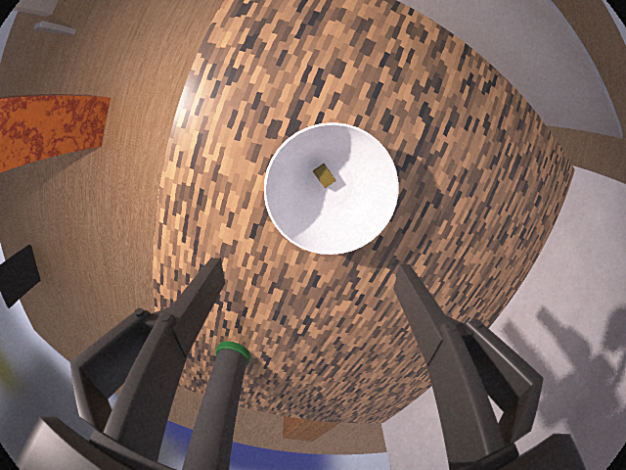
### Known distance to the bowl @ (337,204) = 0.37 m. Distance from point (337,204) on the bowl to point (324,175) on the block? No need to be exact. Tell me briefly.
Straight line: 0.05 m.

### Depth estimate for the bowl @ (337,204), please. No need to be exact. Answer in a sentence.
I'll go with the given 0.37 m.

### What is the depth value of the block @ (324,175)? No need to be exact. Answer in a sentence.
That's 0.34 m.

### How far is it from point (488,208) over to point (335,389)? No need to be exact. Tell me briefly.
Straight line: 0.63 m.

